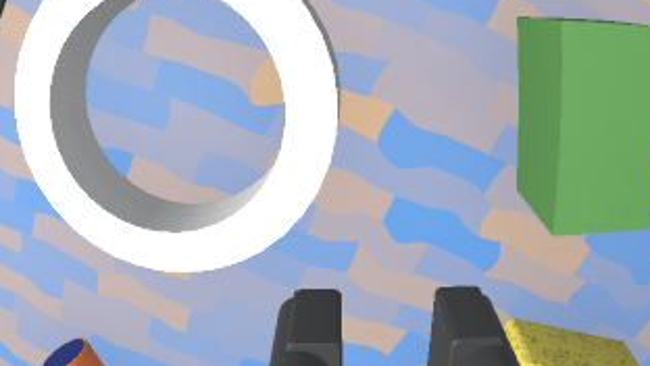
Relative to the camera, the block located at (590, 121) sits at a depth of 0.12m.
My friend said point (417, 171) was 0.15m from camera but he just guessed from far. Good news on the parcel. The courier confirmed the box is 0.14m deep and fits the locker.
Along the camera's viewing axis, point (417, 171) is 0.16m out.
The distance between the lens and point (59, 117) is 0.14m.
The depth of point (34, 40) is 0.13m.
